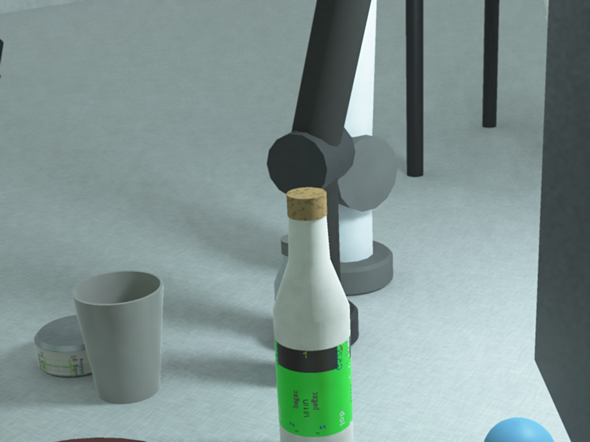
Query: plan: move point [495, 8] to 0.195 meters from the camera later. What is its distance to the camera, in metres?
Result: Approx. 1.81 meters.
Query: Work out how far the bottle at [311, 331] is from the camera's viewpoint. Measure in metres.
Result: Approx. 0.715 meters.
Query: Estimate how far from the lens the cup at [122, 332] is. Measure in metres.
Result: Approx. 0.856 meters.
